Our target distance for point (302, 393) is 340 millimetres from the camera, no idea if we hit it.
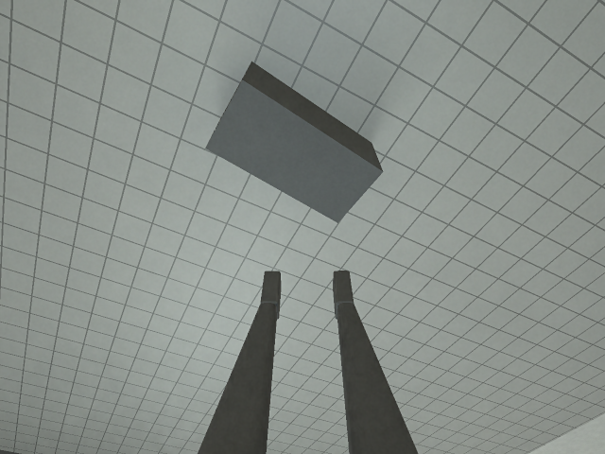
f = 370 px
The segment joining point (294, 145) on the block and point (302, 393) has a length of 259 millimetres.
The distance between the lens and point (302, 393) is 337 millimetres.
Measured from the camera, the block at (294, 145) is 160 millimetres away.
